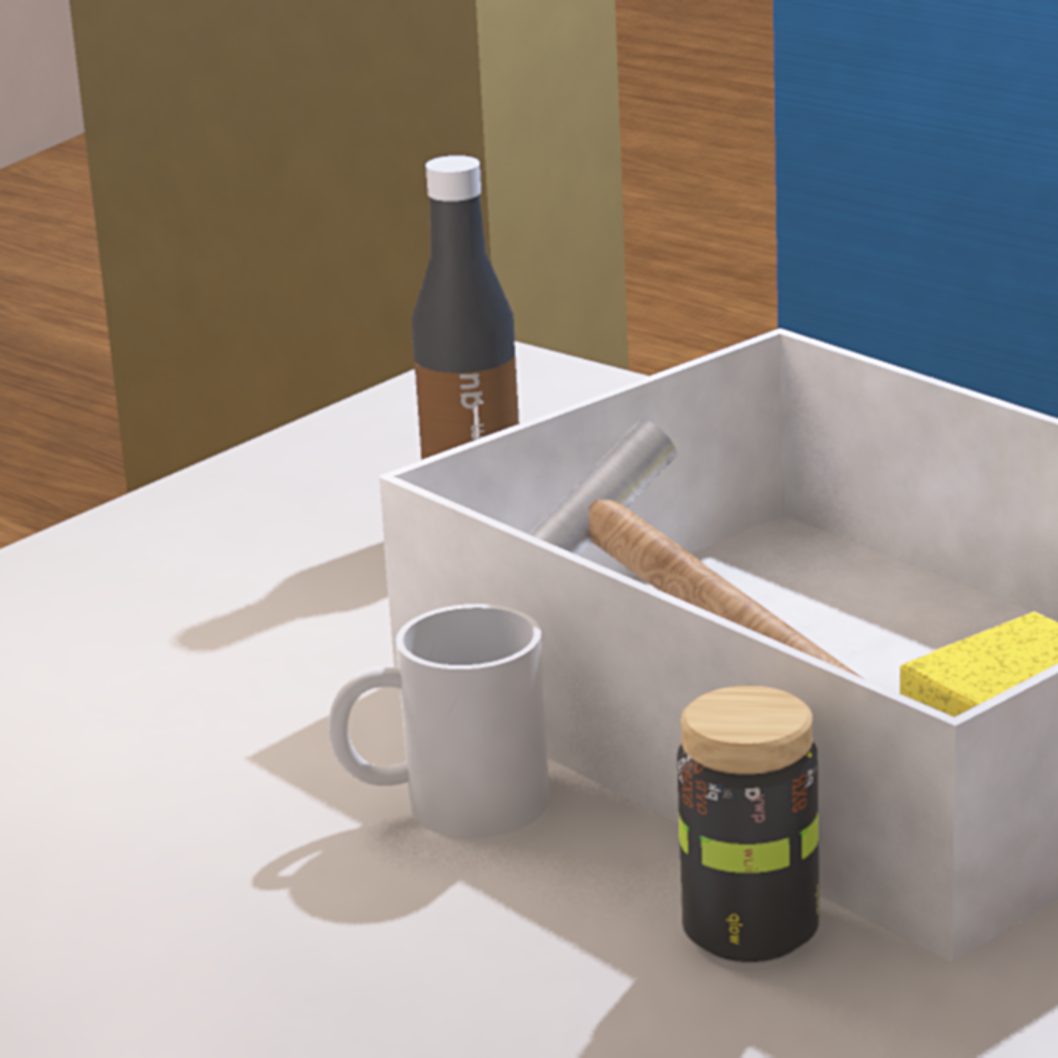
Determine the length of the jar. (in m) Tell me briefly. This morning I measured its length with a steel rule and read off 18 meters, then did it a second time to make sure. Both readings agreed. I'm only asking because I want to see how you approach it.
That 18 meters doesn't fit this picture. I'd estimate 0.12 meters.
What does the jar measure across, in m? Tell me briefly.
About 0.06 meters.
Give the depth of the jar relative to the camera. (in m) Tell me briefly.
The jar sits about 1.22 meters away.
